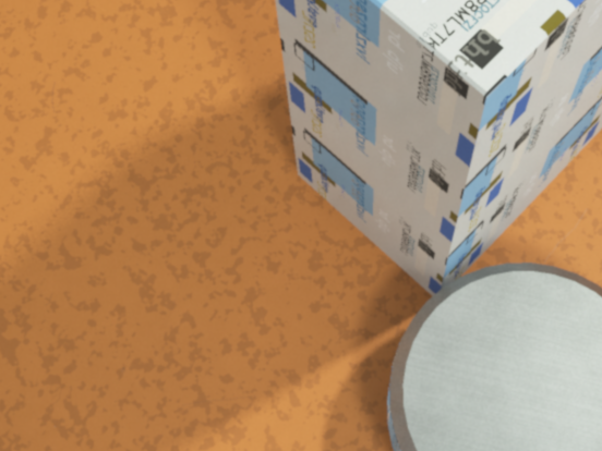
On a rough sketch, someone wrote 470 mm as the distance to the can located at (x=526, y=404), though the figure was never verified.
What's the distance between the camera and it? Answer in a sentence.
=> It's about 366 mm away.
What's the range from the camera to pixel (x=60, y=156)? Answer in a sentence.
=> The camera is 436 mm from pixel (x=60, y=156).
